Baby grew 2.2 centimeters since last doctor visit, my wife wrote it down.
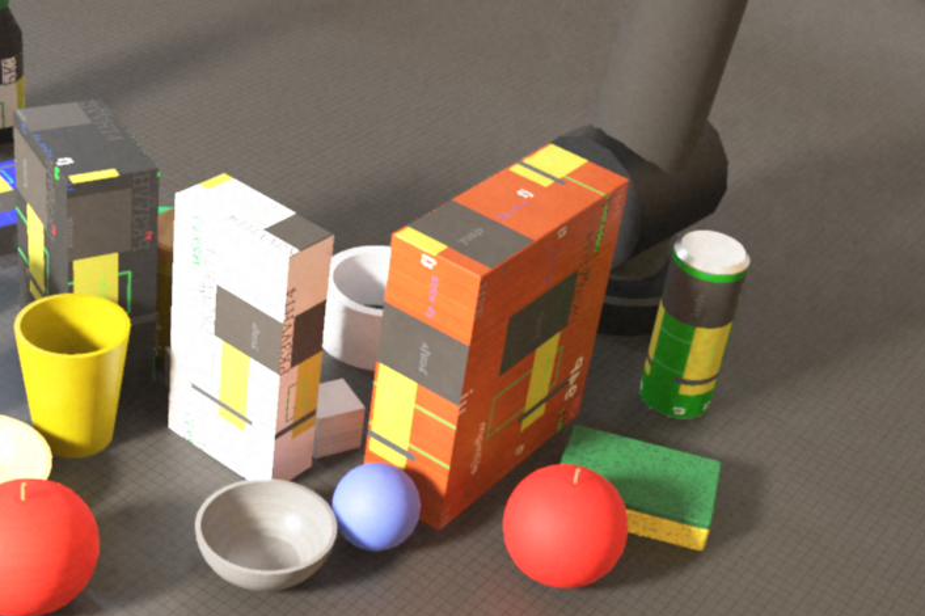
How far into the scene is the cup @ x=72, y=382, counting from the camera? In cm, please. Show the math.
Physical size ≈ 5.7 cm
Edge pixels: (24, 376), (121, 376)
Apparent size = 121 − 24 = 97 px
Focal length ≈ 1530 px
Depth = focal length × physical size / apparent size = 1530 × 5.7 / 97 = 89.9 cm
